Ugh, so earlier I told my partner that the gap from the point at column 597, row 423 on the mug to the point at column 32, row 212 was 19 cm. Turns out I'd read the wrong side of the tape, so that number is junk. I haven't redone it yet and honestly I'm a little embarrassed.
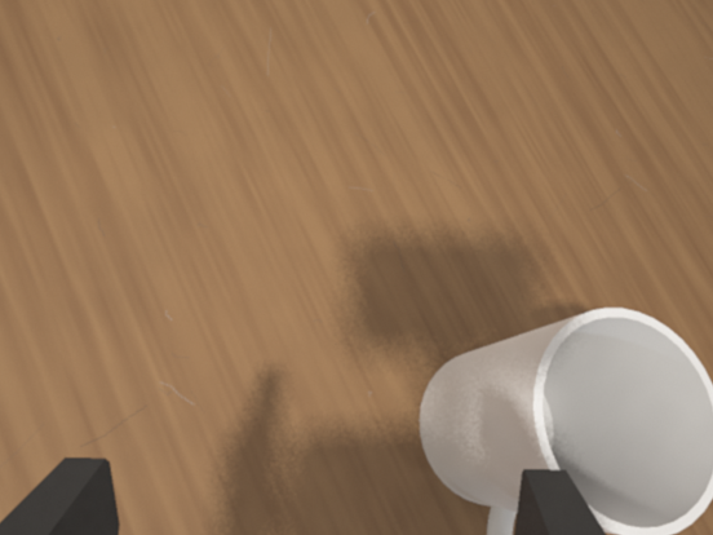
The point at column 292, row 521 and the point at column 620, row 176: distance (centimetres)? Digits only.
25.8

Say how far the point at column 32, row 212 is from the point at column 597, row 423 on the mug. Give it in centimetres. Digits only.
25.6

